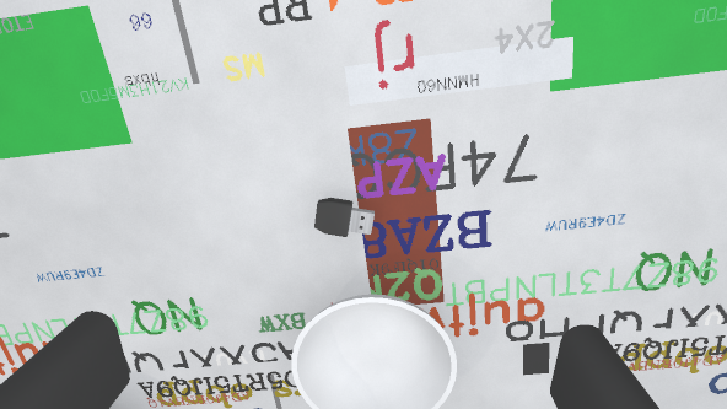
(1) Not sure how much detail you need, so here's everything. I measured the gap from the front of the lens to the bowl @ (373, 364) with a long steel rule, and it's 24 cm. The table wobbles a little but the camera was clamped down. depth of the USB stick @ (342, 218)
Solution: That's 20.7 cm.
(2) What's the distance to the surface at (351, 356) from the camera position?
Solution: It's 23.9 cm away.
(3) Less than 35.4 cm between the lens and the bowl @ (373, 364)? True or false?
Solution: true
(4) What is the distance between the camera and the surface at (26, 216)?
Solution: The camera is 22.4 cm from the surface at (26, 216).
